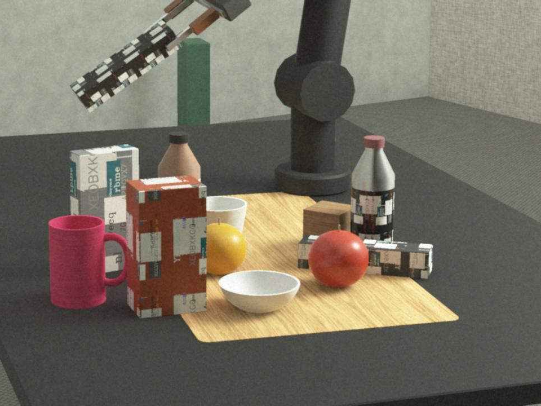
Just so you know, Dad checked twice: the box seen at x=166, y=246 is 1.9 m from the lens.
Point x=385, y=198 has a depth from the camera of 2.1 m.
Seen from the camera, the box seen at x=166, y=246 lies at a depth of 1.9 m.
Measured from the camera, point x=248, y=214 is 2.4 m away.
